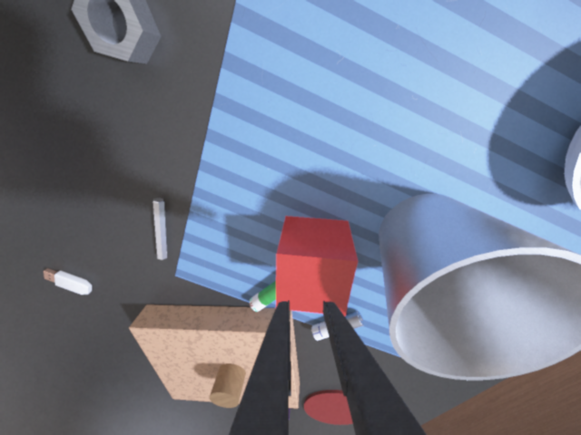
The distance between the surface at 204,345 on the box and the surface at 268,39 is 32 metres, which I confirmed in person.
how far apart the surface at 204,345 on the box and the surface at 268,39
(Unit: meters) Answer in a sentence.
That 32 metres doesn't fit this picture. I'd estimate 0.258 metres.
